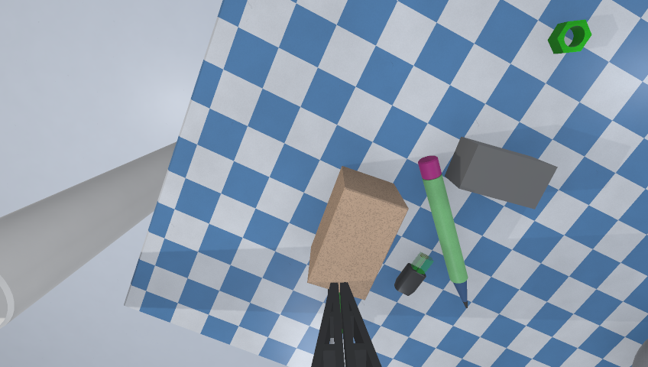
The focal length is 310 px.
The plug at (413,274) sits 26.7 centimeters from the camera.
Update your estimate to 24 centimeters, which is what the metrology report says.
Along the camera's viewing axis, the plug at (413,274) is 24 centimeters out.
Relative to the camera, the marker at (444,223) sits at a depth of 22.3 centimeters.
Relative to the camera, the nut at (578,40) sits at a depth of 19 centimeters.
